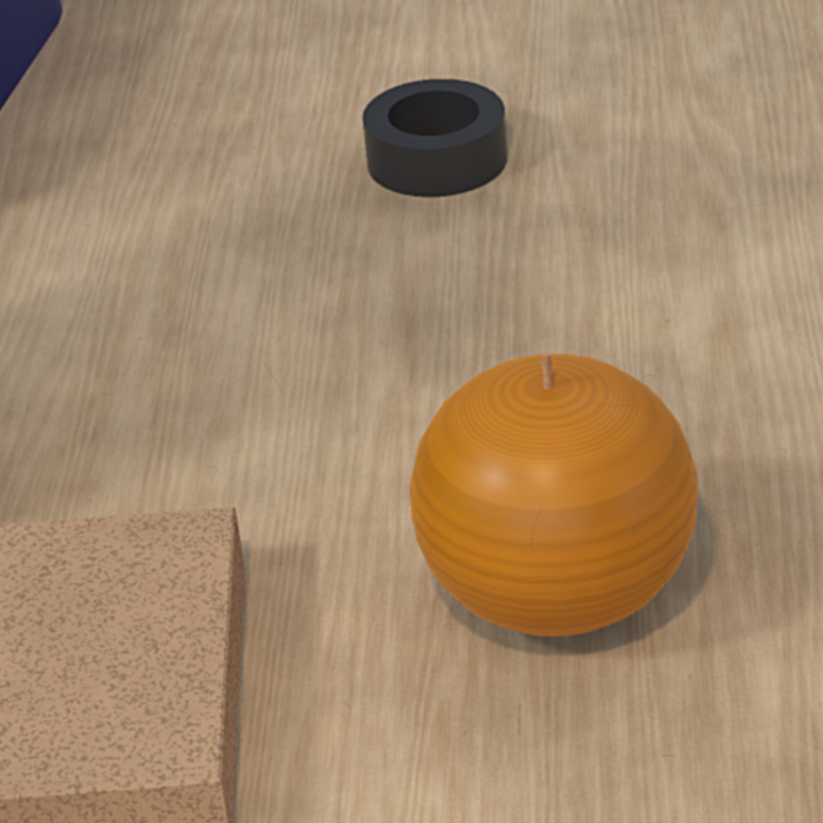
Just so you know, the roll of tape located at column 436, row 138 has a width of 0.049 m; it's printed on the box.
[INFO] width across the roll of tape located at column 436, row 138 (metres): 0.049
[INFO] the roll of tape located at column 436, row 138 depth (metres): 0.856
